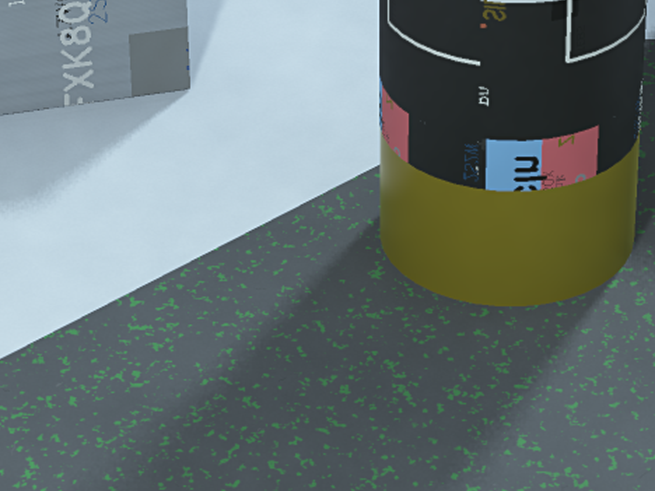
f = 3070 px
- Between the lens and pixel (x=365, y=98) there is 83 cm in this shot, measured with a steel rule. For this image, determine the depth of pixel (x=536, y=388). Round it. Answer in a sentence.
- The camera is 72 cm from pixel (x=536, y=388).
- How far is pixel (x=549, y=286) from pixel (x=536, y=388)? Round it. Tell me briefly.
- 3 cm
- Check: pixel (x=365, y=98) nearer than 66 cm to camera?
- no
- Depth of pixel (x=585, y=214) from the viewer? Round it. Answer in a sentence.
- It's 74 cm away.
